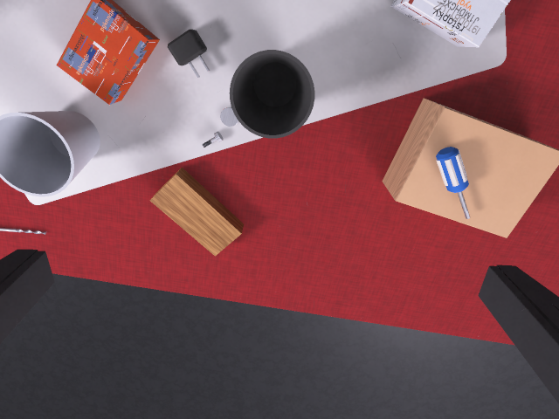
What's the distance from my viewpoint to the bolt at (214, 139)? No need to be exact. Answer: 0.42 metres
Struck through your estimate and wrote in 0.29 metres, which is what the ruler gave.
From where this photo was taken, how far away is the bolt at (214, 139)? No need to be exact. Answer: 0.29 metres
